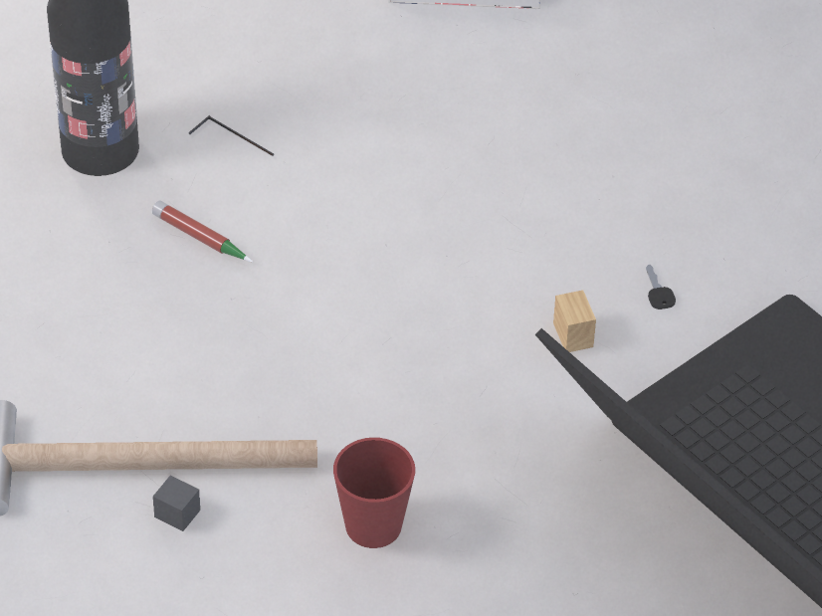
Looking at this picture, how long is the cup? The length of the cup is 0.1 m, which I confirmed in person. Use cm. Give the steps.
Real span = 10.0 cm (from the question)
No estimate is needed, so the answer is 10.0 cm.
